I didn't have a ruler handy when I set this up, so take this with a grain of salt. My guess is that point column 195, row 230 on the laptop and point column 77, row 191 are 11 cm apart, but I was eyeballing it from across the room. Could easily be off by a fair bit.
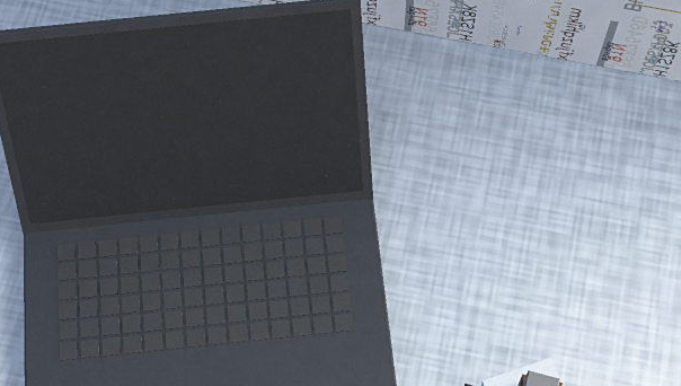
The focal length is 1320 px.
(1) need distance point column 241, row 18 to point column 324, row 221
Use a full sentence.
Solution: The segment joining point column 241, row 18 and point column 324, row 221 has a length of 21.1 cm.
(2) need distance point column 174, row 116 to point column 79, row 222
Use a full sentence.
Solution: The distance from point column 174, row 116 to point column 79, row 222 is 14.3 cm.
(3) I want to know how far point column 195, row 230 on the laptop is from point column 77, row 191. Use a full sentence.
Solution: The 3D distance between point column 195, row 230 on the laptop and point column 77, row 191 comes to 11.4 cm.
